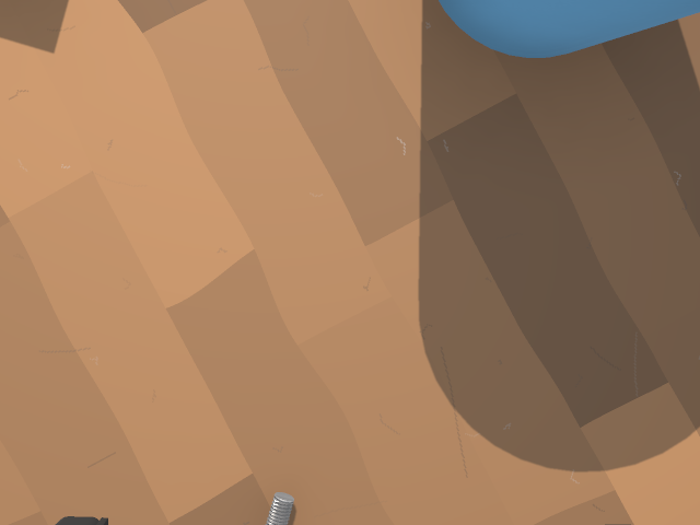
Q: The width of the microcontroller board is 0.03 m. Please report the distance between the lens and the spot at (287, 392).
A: The depth is 0.198 m.
